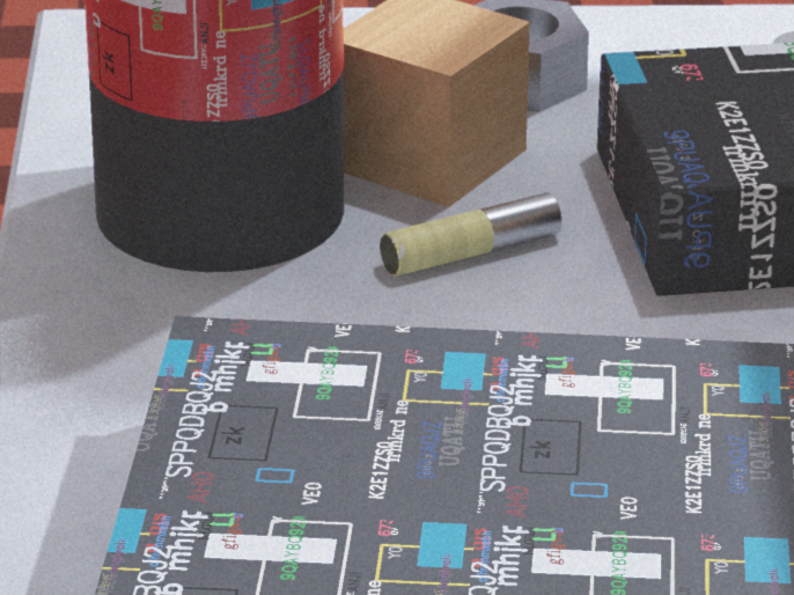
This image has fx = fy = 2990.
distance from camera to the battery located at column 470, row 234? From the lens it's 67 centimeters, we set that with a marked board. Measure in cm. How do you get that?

Distance from the camera ≈ 67.0 cm (as stated)
No estimate is needed, so the answer is 67.0 cm.
